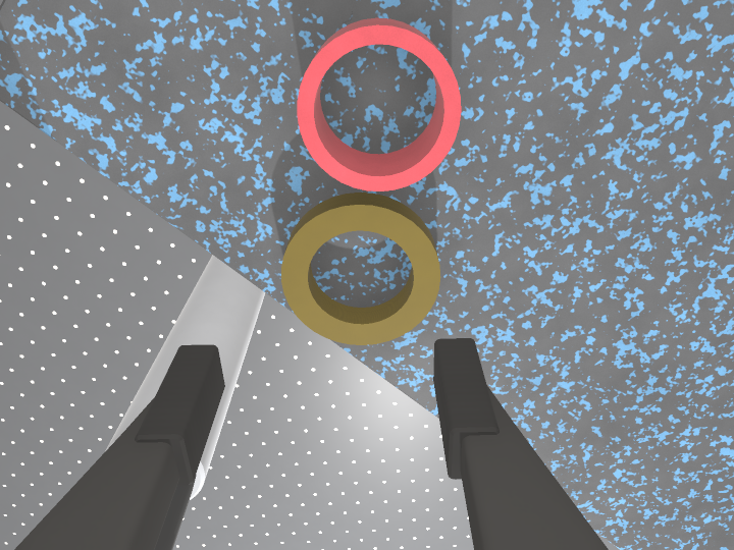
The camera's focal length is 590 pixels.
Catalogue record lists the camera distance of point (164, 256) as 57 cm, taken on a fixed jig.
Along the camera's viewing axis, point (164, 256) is 57 cm out.
